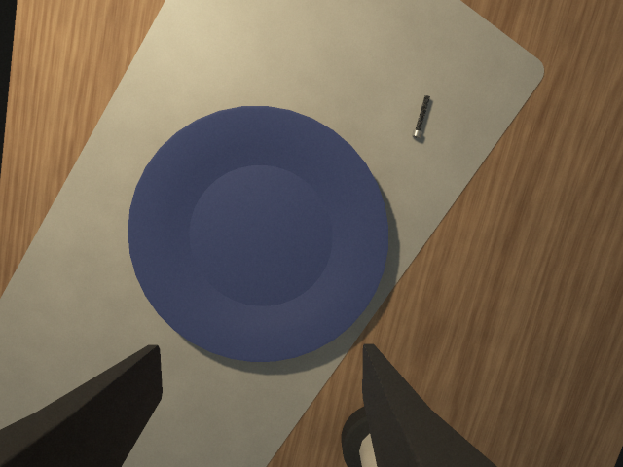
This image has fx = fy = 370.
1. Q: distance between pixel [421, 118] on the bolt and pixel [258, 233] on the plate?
20.4 cm.
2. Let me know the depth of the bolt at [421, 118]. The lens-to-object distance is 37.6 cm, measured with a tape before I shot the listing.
37.6 cm.
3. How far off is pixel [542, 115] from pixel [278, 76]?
27.3 cm.
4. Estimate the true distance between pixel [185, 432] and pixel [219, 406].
5.2 cm.
